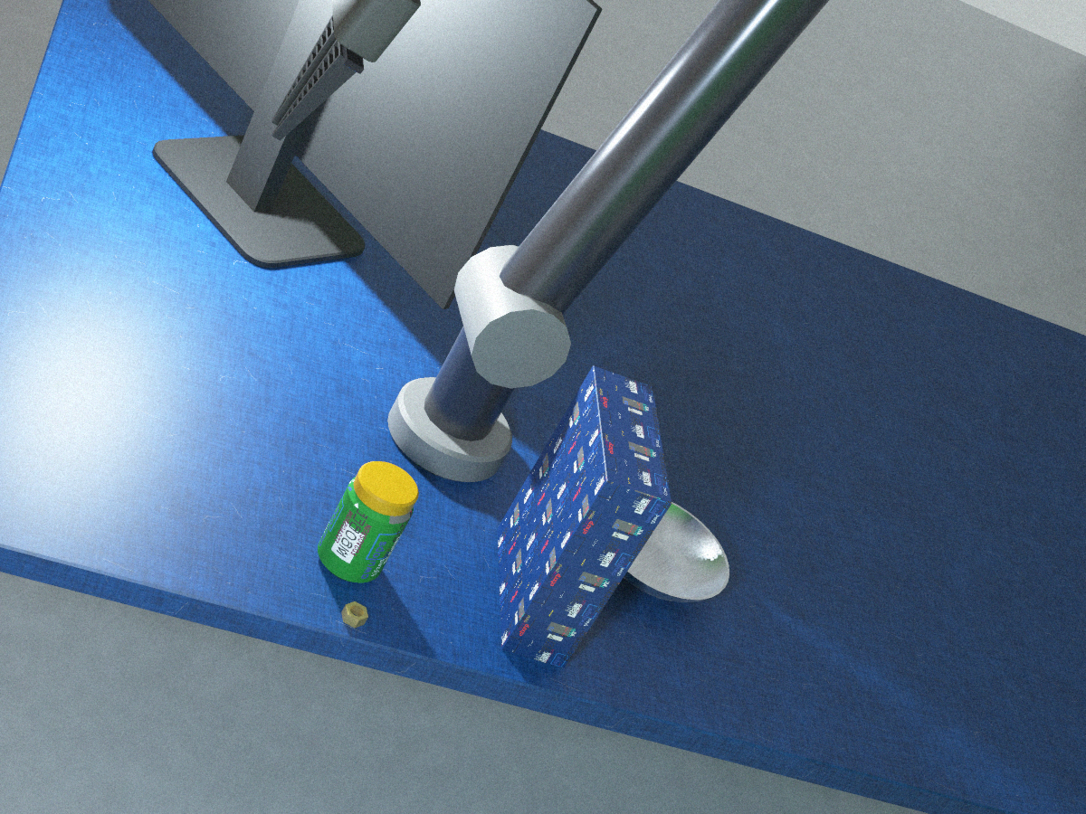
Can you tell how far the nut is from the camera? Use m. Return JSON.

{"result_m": 1.48}

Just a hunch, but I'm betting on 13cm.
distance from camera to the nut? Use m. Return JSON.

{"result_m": 1.48}

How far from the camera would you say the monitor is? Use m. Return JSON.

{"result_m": 1.78}

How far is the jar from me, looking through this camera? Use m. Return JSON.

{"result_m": 1.47}

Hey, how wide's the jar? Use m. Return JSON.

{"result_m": 0.06}

